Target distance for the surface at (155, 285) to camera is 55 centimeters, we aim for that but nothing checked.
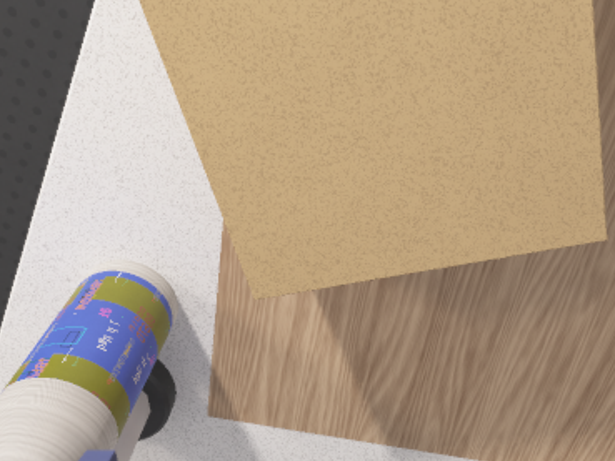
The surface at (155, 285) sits 51 centimeters from the camera.
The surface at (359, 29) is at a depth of 33 centimeters.
